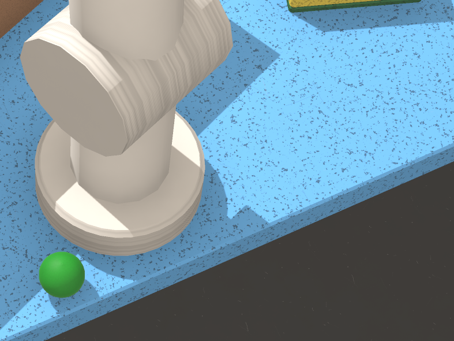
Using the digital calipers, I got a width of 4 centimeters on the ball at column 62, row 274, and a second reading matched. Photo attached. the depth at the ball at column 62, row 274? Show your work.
Physical size = 4.0 cm (given)
Endpoints: (38, 274), (84, 274)
Size in pixels = 84 - 38 = 46 px
Focal length ≈ 1600 px
Distance = focal length · physical size / size in pixels = 1600 · 4.0 / 46 = 139.1 cm
